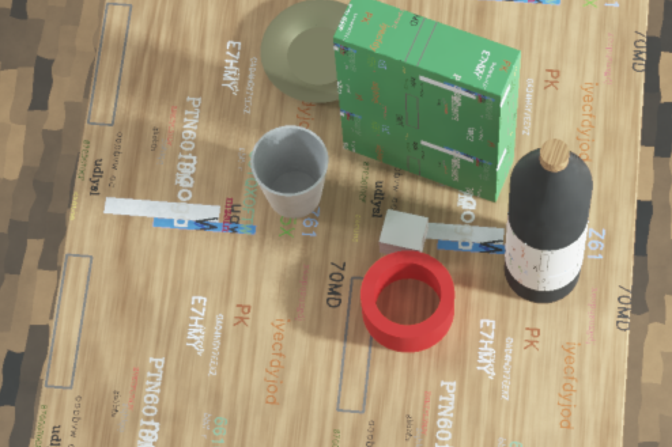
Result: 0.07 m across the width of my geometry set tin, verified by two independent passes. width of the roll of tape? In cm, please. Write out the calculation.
Depth ≈ 249.6 cm
Endpoints: (361, 301), (453, 301)
Span in pixels = 453 - 361 = 92 px
Focal length ≈ 2220 px
Real span = depth * span in pixels / focal length = 249.6 * 92 / 2220 = 10.3 cm
